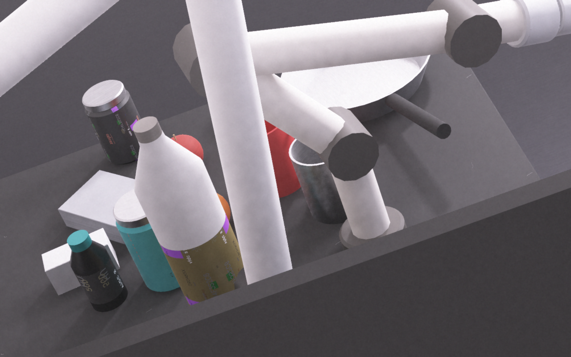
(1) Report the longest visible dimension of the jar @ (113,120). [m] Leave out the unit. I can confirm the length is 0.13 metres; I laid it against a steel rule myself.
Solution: 0.13
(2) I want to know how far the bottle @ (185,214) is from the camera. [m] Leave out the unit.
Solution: 1.37
